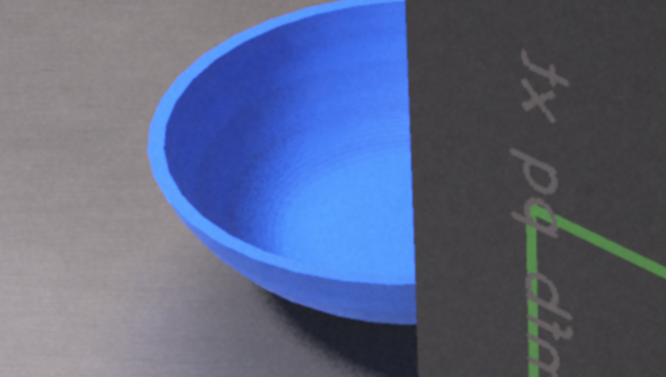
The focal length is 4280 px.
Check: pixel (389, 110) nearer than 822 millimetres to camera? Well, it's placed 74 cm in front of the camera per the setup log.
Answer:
Yes
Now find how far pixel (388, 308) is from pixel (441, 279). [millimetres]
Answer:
Approximately 299 millimetres
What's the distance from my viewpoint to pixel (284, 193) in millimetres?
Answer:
Approximately 726 millimetres
